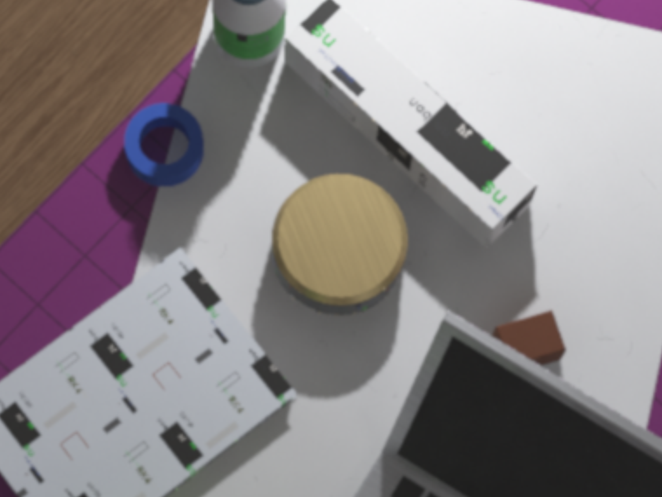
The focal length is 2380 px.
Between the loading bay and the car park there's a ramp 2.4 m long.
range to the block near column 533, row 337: 1.5 m.
